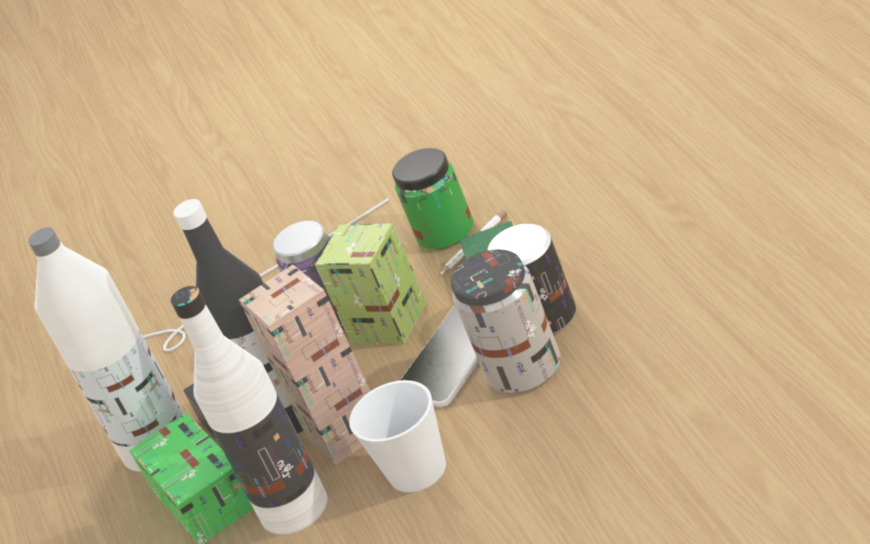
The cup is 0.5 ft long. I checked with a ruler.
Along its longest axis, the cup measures 0.5 ft.
